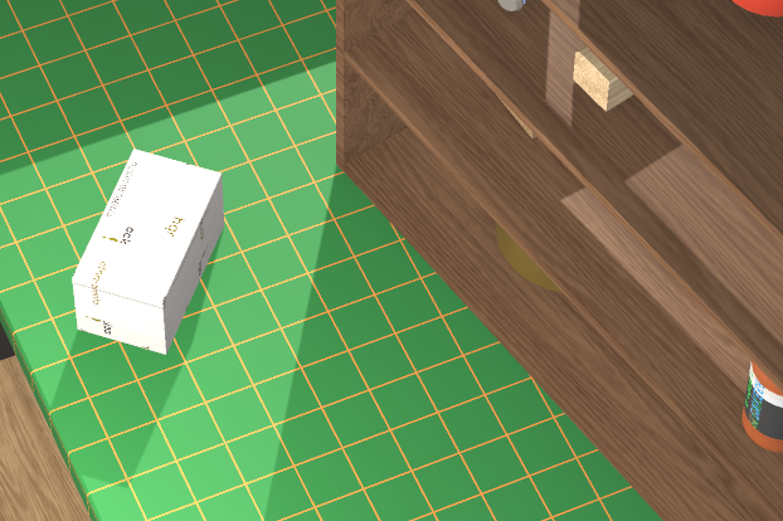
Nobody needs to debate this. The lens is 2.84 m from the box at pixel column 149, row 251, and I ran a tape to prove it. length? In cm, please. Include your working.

Depth = 284.0 cm (as stated)
Endpoints: (109, 337), (187, 164)
Apparent size = sqrt((187 - 109)^2 + (337 - 164)^2) = 190 px
Focal length: about 3480 px
Actual size = depth * apparent size / focal length = 284.0 * 190 / 3480 = 15.5 cm
